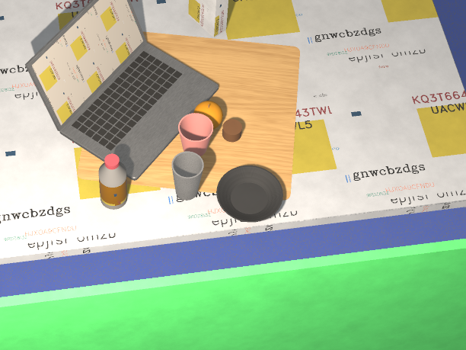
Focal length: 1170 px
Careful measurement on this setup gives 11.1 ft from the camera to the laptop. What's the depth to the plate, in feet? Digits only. 10.5
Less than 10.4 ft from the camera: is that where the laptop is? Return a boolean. False
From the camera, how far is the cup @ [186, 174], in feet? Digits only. 10.4
